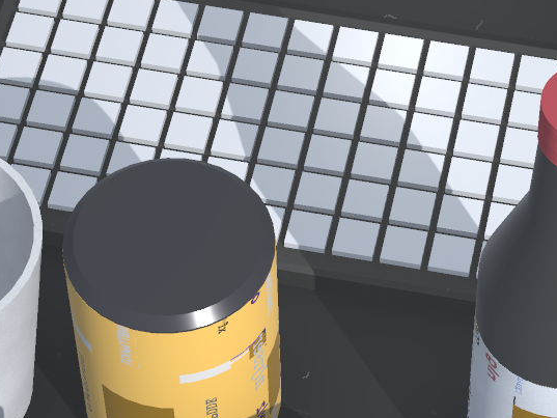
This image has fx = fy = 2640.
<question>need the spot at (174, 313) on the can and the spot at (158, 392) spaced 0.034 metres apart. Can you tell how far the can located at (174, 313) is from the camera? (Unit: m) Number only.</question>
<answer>0.897</answer>
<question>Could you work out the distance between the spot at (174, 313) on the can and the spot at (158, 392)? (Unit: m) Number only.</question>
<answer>0.044</answer>
